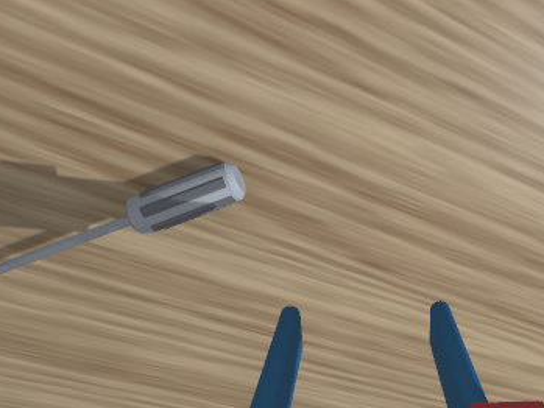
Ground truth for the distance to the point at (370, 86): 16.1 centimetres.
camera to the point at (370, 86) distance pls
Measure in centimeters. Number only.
16.1

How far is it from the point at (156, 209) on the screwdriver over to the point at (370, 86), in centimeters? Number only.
9.4

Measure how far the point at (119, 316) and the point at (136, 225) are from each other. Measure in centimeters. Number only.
6

